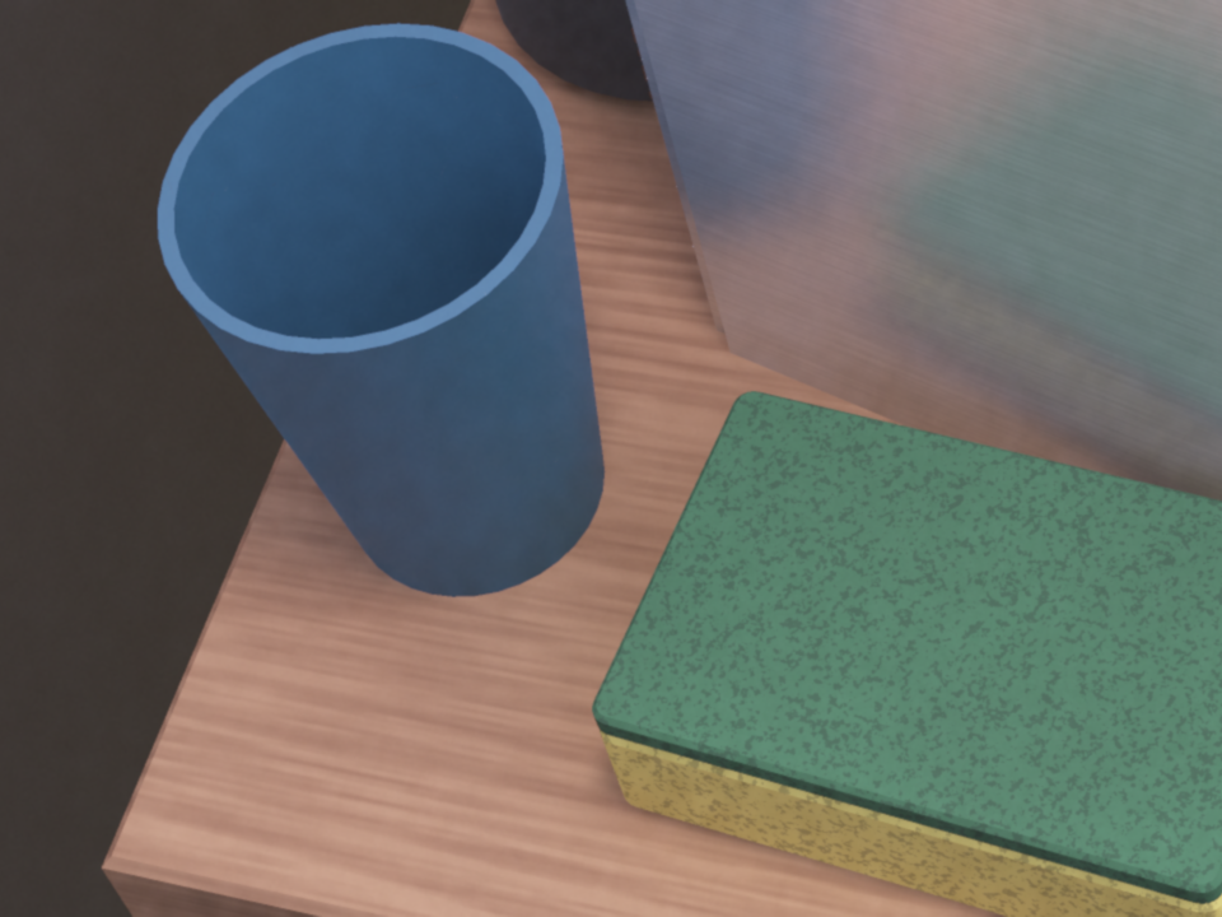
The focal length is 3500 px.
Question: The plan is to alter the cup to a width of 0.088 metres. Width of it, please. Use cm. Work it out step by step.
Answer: Distance from the camera ≈ 61.2 cm
Edge pixels: (212, 338), (581, 289)
Span in pixels = √((581 - 212)² + (338 - 289)²) = 372 px
Physical span = distance from the camera · span in pixels / focal length = 61.2 · 372 / 3500 = 6.5 cm
